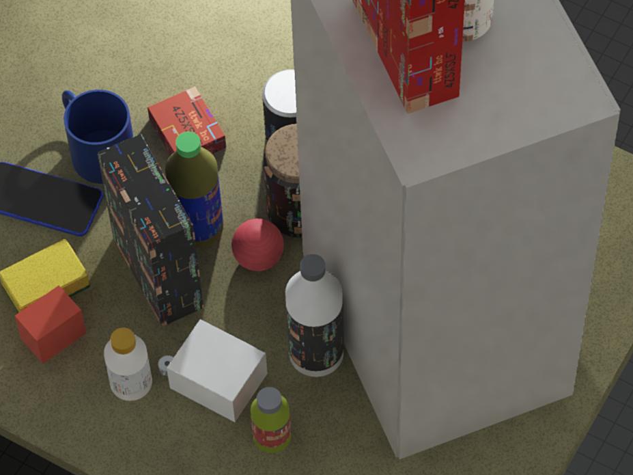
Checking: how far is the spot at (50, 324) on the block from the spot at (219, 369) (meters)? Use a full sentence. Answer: As the crow flies, the spot at (50, 324) on the block to the spot at (219, 369) is 0.22m.
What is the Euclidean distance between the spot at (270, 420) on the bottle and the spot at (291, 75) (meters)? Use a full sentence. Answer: The distance from the spot at (270, 420) on the bottle to the spot at (291, 75) is 0.48m.
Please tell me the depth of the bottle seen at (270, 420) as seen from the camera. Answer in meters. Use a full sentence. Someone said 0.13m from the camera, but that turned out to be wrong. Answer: Relative to the camera, the bottle seen at (270, 420) sits at a depth of 2.76m.
